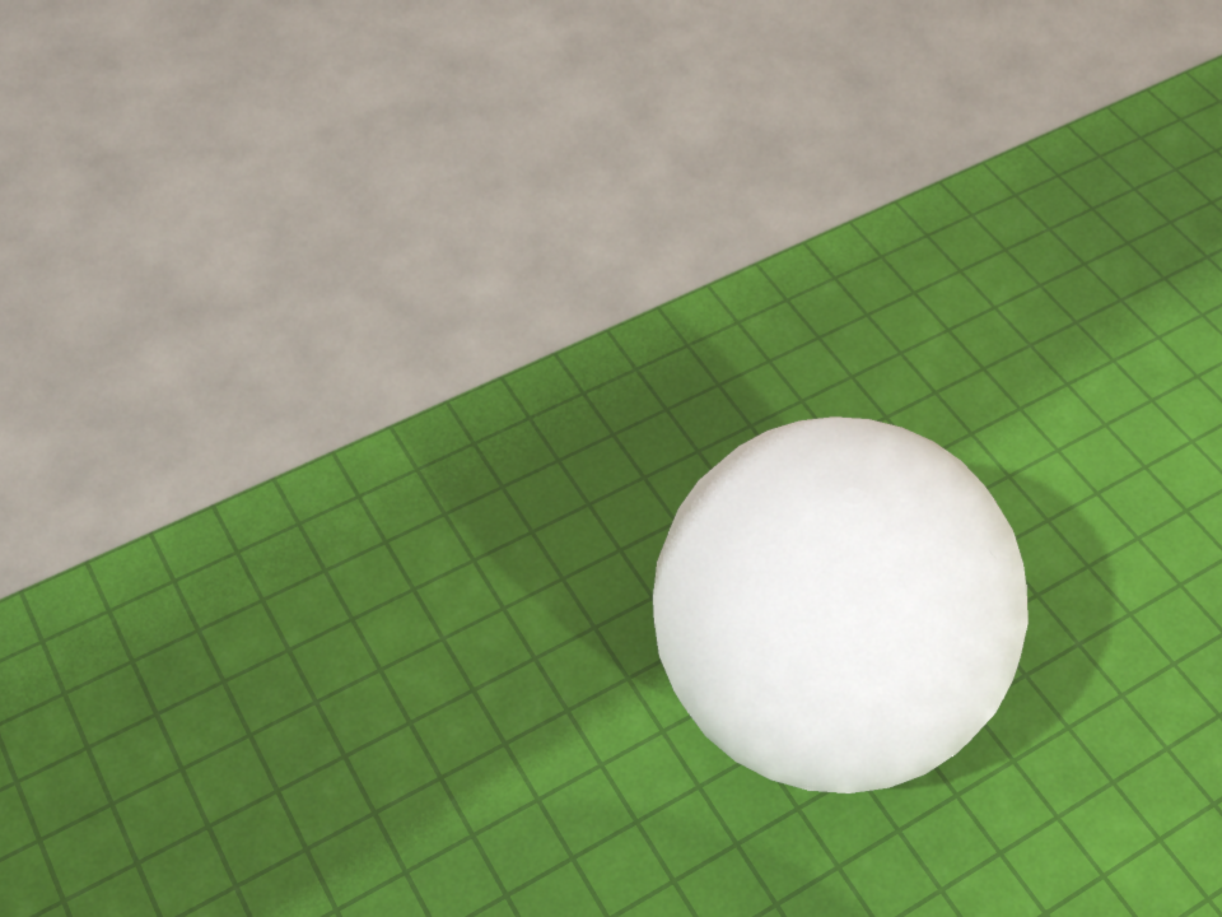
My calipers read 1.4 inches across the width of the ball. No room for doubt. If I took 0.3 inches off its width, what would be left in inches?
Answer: That would be 1.1 inches.
